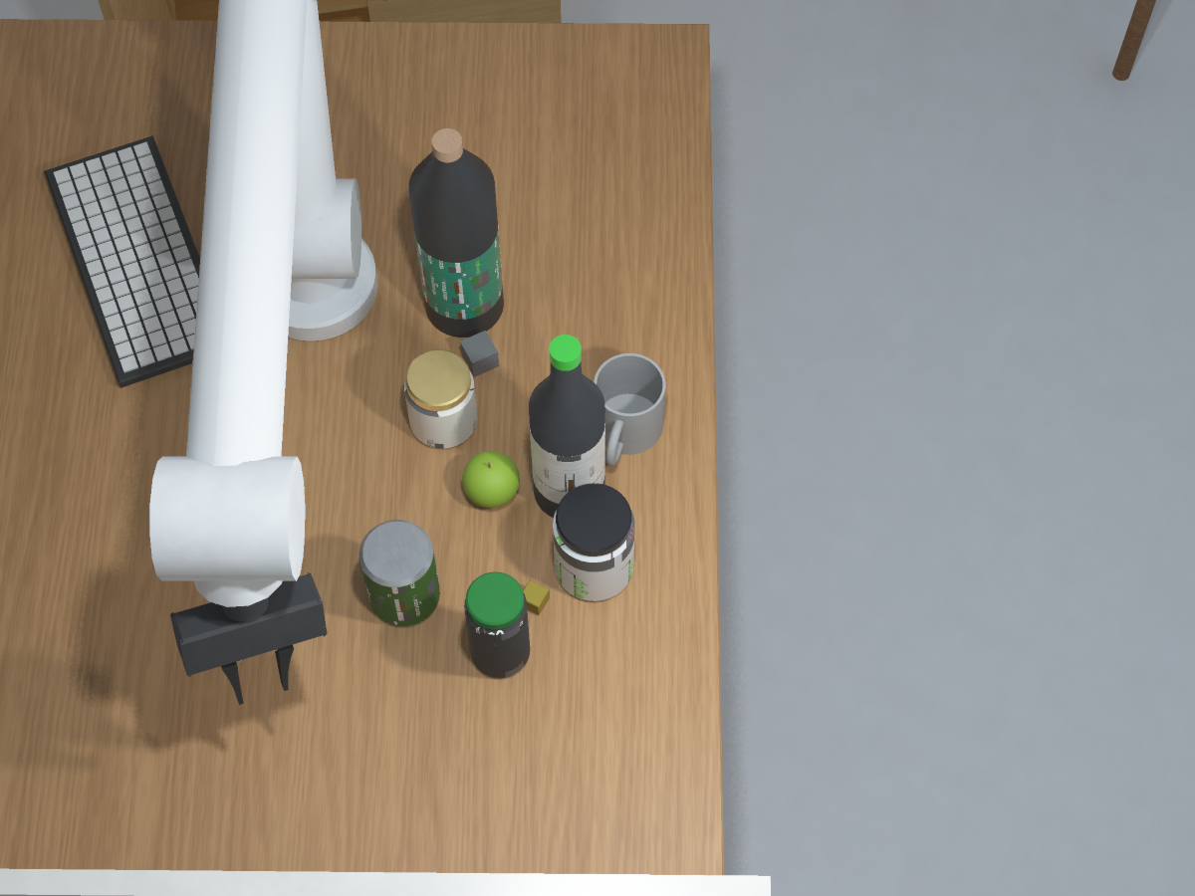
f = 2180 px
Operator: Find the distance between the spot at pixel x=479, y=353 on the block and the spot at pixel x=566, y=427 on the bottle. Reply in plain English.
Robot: The direct distance between the spot at pixel x=479, y=353 on the block and the spot at pixel x=566, y=427 on the bottle works out to 0.27m.
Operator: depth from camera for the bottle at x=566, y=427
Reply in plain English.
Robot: The bottle at x=566, y=427 is at a depth of 2.13m.
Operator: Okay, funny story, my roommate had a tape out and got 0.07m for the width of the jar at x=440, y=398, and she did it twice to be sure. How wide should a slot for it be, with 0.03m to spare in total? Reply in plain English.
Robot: That would be 0.1m.
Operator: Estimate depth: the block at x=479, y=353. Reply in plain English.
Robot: The camera is separated from the block at x=479, y=353 by 2.29m.
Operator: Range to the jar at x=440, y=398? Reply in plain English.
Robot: The camera is separated from the jar at x=440, y=398 by 2.2m.
